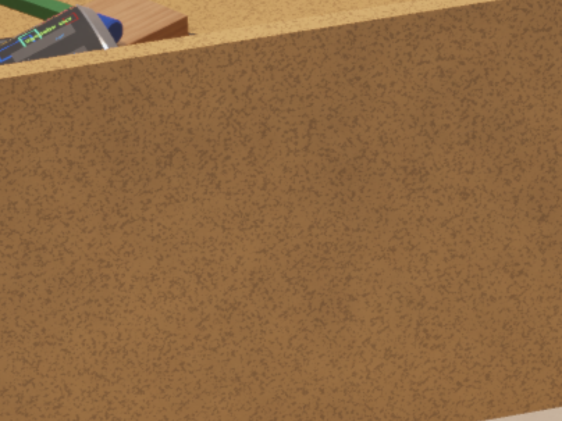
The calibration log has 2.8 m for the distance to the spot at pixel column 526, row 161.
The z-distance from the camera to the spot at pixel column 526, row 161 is 2.8 m.
